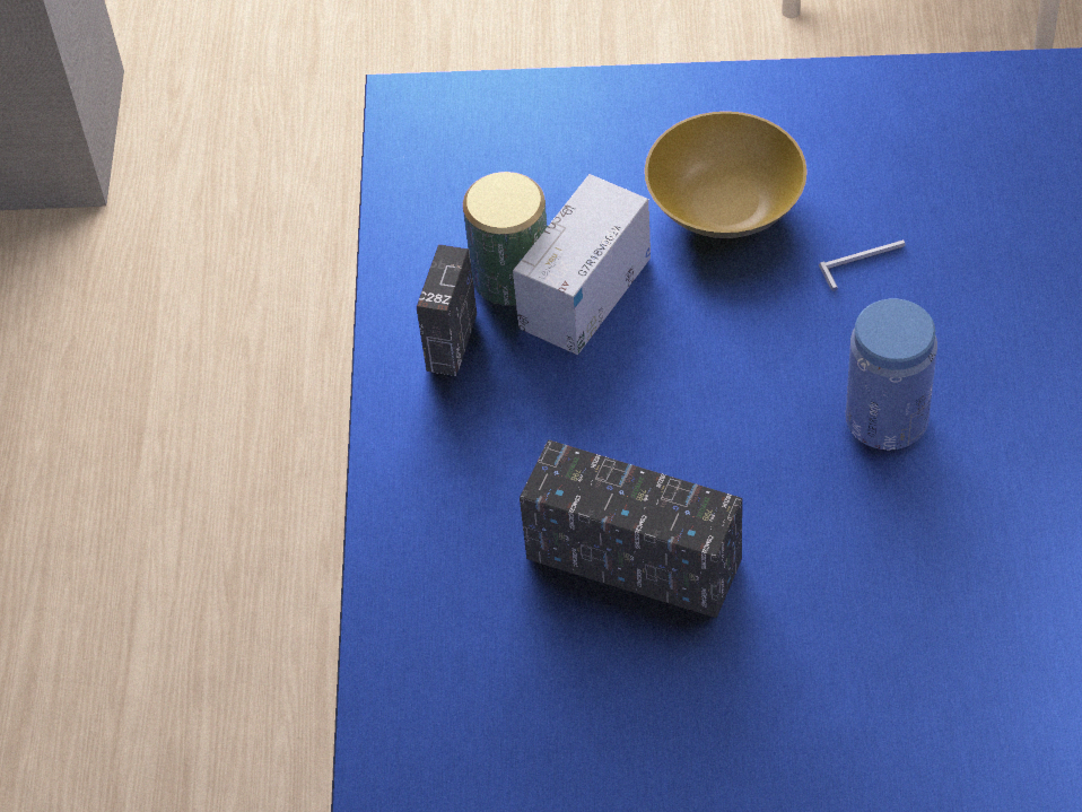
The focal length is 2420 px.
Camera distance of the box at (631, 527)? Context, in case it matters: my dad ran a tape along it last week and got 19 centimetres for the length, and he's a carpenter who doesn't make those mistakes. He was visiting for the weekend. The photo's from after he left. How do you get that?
Real size ~ 19.0 cm (your figure)
Opposite edges: (522, 493), (739, 561)
Size in pixels = sqrt((739 - 522)**2 + (561 - 493)**2) = 227 px
Distance = focal length * real size / size in pixels = 2420 * 19.0 / 227 = 202.6 cm
